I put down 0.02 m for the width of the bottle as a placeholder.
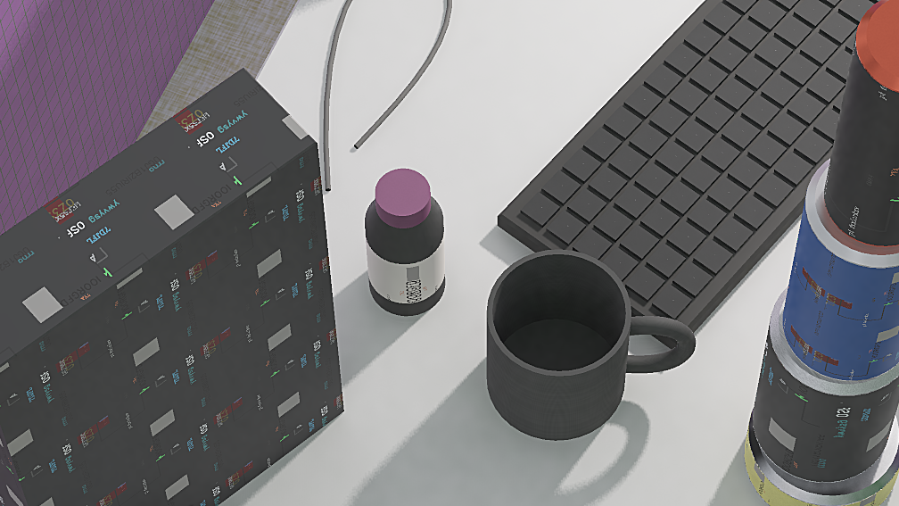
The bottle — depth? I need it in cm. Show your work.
Real size ~ 4.2 cm
Edges: (366, 243), (444, 240)
Size in pixels = sqrt((444 - 366)**2 + (243 - 240)**2) = 78 px
Focal length ~ 2800 px
Depth = focal length * real size / size in pixels = 2800 * 4.2 / 78 = 150.8 cm
